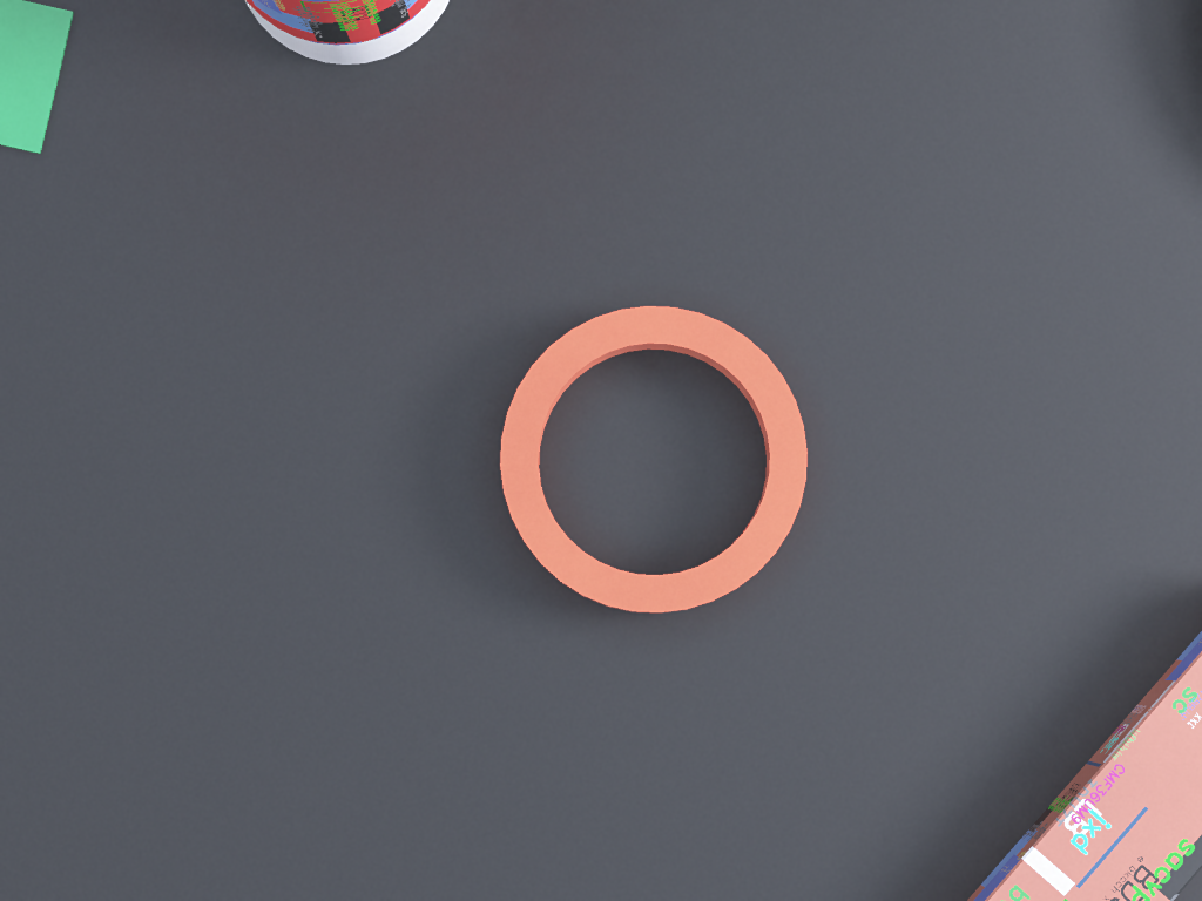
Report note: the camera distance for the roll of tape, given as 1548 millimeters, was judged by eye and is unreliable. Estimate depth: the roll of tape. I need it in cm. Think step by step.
Physical size: about 10.0 cm
Opposite edges: (517, 527), (790, 391)
Size in the image = sqrt((790 - 517)^2 + (527 - 391)^2) = 305 px
Focal length: about 3570 px
Depth = focal length * physical size / size in the image = 3570 * 10.0 / 305 = 117.0 cm
